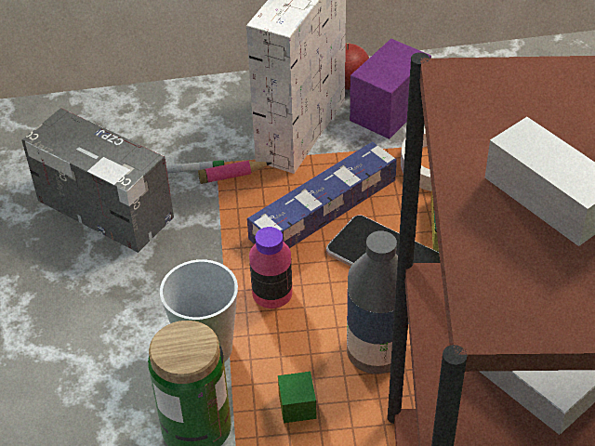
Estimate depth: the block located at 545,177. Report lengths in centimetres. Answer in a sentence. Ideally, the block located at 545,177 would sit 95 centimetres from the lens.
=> I'd estimate 68.7 centimetres.
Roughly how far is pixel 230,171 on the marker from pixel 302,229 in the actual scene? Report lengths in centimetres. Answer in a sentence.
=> That's roughly 14 centimetres.
